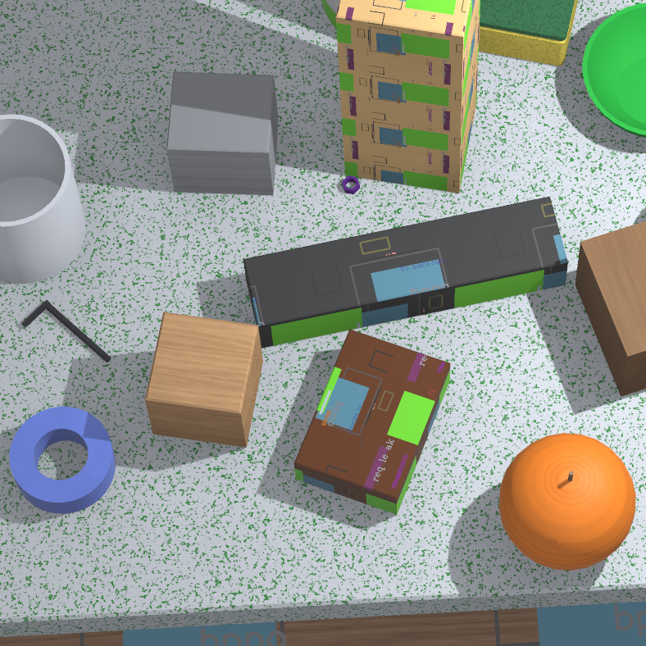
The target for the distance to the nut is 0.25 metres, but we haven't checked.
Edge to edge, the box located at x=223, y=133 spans 0.07 metres.
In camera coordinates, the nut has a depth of 1.69 metres.
